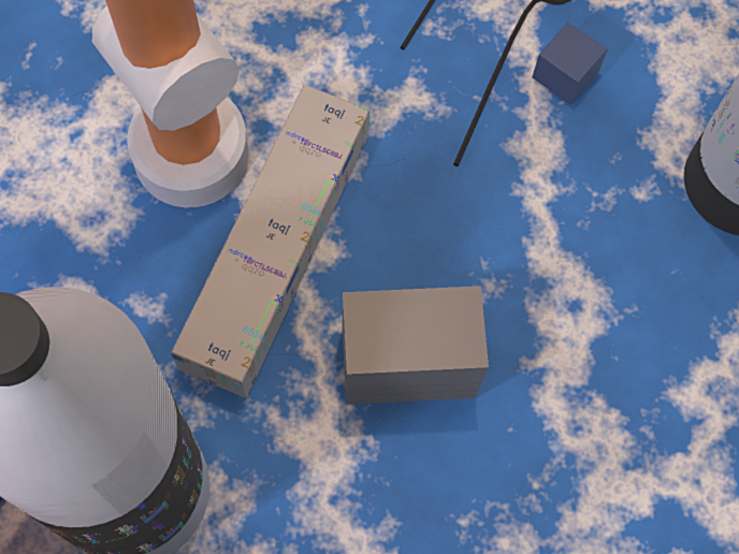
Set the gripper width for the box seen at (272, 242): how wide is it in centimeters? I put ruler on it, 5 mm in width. Roughly 5cm. The 5 mm figure must have the wrong number or unit.
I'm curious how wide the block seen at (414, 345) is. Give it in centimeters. I'd put it at 7.9cm.
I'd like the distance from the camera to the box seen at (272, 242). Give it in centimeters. It's 73.4cm away.
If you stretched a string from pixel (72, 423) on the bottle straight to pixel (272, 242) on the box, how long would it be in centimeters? approx 28.3cm
